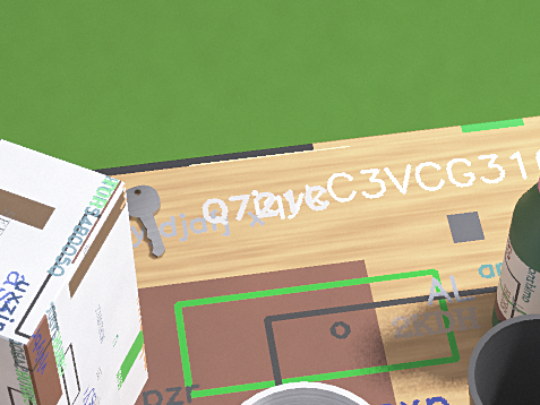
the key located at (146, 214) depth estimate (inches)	36
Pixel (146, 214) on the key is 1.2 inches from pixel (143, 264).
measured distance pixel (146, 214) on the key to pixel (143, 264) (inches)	1.2
